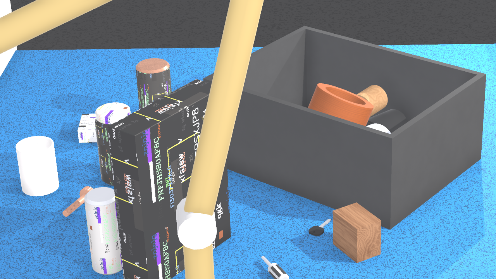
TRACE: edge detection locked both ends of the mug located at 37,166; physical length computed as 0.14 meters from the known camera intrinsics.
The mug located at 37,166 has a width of 0.08 meters.
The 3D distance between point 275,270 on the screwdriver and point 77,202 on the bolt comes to 0.53 meters.
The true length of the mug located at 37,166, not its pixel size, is 0.14 meters.
